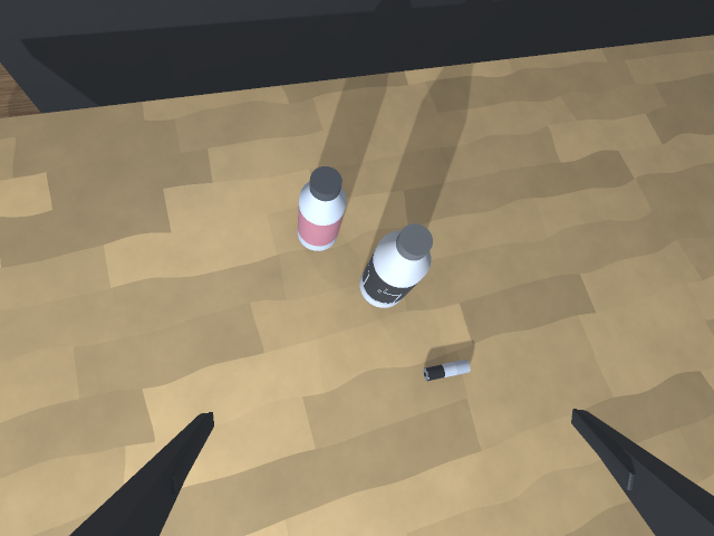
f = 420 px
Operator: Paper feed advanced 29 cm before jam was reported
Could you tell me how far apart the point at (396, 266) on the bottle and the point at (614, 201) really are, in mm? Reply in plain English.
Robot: The segment joining the point at (396, 266) on the bottle and the point at (614, 201) has a length of 391 mm.
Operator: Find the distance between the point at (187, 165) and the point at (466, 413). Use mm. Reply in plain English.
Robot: The segment joining the point at (187, 165) and the point at (466, 413) has a length of 429 mm.
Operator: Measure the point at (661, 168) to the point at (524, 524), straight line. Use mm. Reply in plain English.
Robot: The point at (661, 168) and the point at (524, 524) are 527 mm apart.
